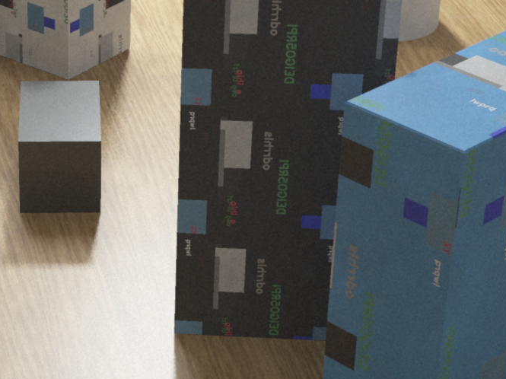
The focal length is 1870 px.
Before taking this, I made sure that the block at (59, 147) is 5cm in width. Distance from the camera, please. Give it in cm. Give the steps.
Actual size = 5.0 cm (as stated)
Edge pixels: (18, 146), (100, 146)
Size in pixels = 100 - 18 = 82 px
Distance from the camera = focal length × actual size / size in pixels = 1870 × 5.0 / 82 = 114.0 cm
